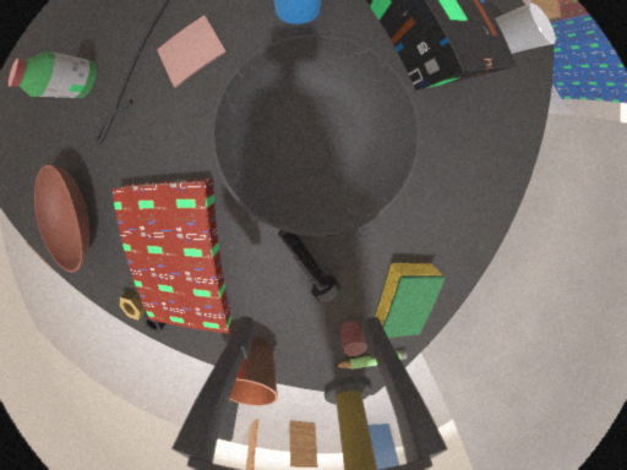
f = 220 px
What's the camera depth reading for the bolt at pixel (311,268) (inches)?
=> 8.4 inches
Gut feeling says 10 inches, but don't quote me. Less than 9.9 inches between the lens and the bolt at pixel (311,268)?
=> yes
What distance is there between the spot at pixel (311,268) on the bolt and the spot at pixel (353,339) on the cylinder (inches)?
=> 4.3 inches
